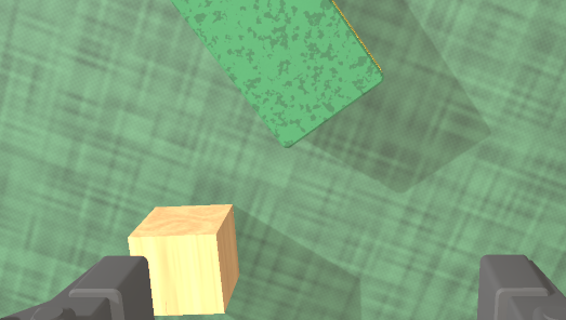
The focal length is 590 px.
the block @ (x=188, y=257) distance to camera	29 cm
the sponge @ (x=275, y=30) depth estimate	26 cm
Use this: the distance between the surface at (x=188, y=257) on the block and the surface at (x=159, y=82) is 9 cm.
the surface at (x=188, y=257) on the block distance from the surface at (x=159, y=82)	9 cm
